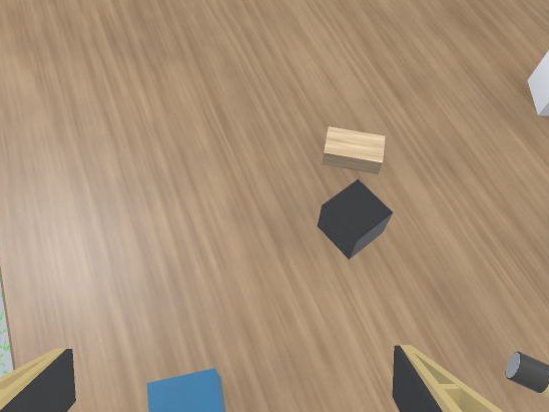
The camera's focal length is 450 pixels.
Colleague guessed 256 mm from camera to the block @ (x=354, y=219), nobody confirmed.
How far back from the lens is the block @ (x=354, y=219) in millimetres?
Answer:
225
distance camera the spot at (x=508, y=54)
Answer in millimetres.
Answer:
324
